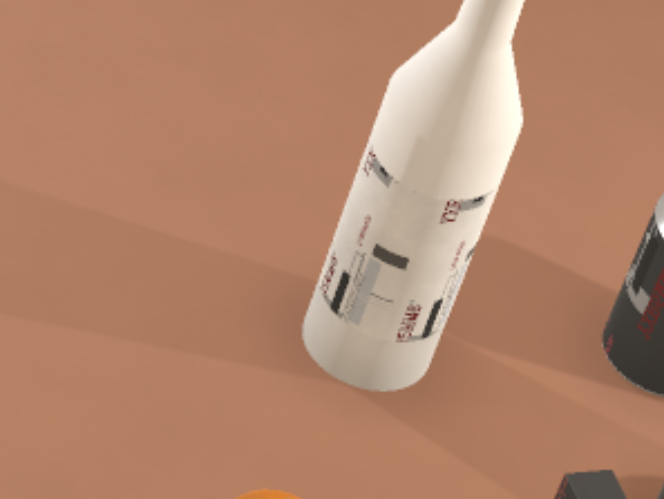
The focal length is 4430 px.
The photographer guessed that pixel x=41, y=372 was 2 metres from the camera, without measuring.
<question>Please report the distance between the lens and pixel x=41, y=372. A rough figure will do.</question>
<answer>2.4 metres.</answer>
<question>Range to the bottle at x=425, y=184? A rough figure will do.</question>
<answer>2.4 metres.</answer>
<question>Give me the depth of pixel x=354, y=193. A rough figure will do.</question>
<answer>2.5 metres.</answer>
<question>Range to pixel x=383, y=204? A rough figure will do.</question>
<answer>2.4 metres.</answer>
